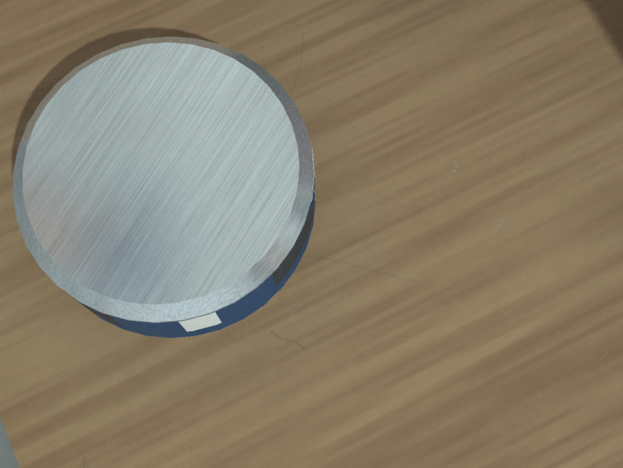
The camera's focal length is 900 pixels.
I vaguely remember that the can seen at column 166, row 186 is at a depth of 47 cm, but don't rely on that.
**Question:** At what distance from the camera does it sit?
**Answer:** Around 25 cm.

